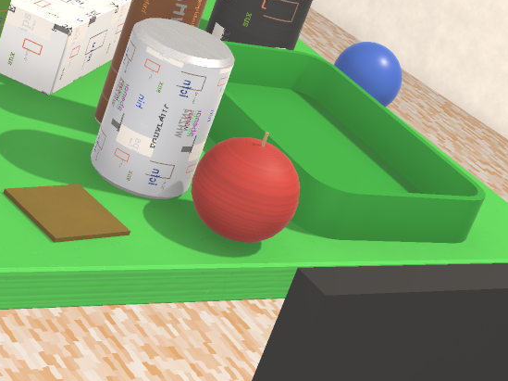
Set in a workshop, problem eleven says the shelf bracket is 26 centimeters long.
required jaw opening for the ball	6 centimeters.
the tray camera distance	114.9 centimeters.
